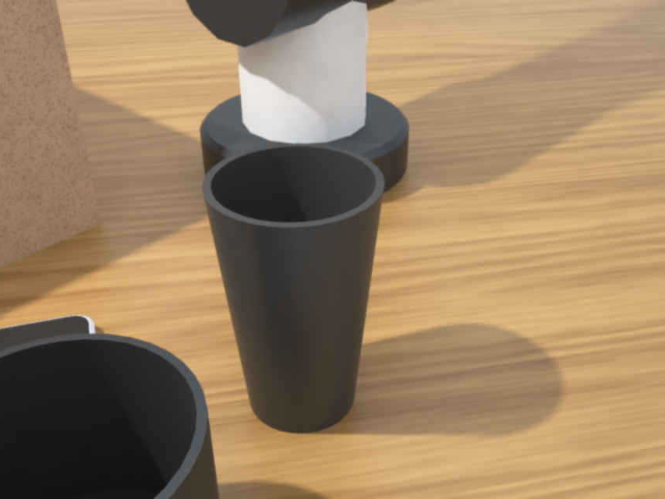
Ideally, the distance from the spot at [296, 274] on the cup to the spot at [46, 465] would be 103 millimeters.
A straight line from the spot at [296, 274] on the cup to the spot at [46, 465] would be 110 millimeters long.
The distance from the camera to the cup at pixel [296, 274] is 252 millimeters.
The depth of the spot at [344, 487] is 281 millimeters.
